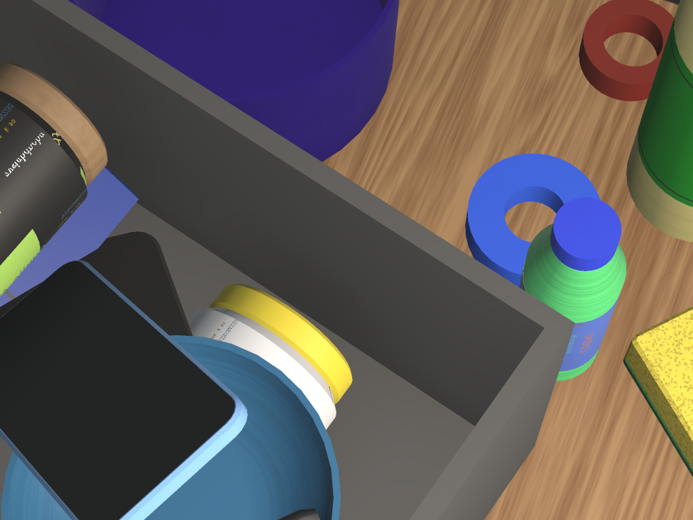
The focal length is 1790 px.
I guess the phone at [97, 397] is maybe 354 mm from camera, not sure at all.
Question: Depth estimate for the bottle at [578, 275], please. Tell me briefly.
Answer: 796 mm or so.

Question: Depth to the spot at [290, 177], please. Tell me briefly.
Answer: Roughly 770 mm.

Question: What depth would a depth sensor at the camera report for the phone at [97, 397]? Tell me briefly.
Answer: 728 mm from the camera.

